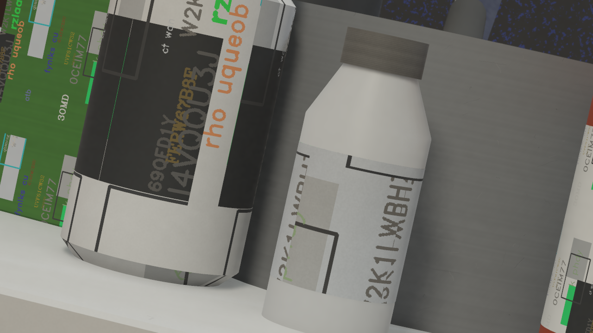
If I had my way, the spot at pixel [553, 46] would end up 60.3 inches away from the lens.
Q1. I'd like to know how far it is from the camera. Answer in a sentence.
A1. The spot at pixel [553, 46] is at a depth of 138.6 inches.

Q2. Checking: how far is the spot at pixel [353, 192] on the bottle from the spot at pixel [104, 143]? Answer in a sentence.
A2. The spot at pixel [353, 192] on the bottle and the spot at pixel [104, 143] are 4.2 inches apart.

